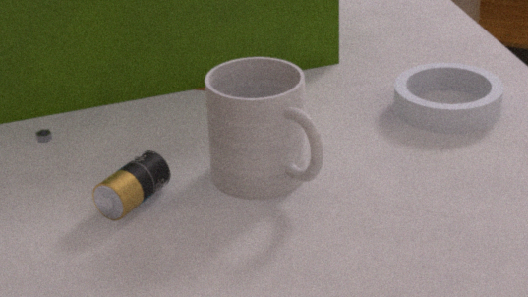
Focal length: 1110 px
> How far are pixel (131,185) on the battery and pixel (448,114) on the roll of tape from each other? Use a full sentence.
The Euclidean distance from pixel (131,185) on the battery to pixel (448,114) on the roll of tape measures 292 millimeters.
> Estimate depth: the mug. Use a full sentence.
The range from the camera to the mug is 870 millimeters.
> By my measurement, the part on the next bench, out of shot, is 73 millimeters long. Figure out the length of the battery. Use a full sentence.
The overall length of the battery works out to 67 millimeters.
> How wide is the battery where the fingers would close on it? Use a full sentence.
Edge to edge, the battery spans 32 millimeters.
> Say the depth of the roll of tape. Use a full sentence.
In camera coordinates, the roll of tape has a depth of 968 millimeters.
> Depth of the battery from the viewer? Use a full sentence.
The battery sits 878 millimeters from the camera.
